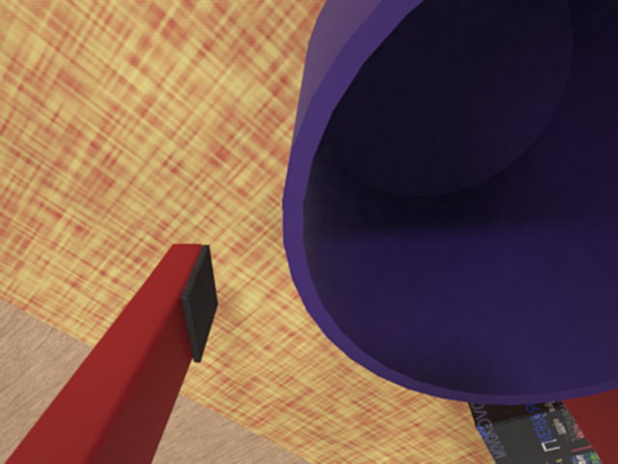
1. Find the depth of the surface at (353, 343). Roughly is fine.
7 centimetres
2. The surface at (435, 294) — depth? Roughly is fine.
10 centimetres
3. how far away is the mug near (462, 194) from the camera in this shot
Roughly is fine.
14 centimetres
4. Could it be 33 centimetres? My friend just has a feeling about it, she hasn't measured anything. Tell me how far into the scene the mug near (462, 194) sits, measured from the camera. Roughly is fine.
14 centimetres
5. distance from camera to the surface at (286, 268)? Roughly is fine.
17 centimetres
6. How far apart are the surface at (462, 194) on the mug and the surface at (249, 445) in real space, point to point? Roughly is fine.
190 centimetres
